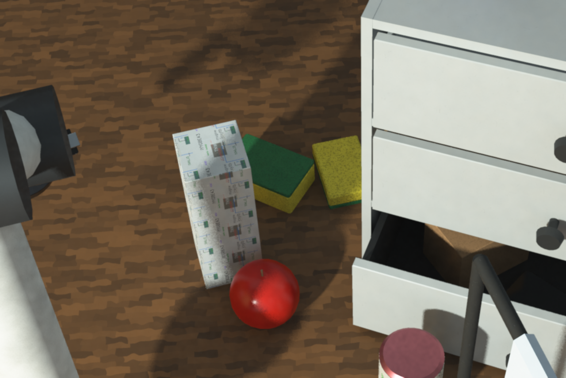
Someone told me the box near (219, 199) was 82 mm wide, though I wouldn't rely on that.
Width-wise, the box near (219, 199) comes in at 74 mm.
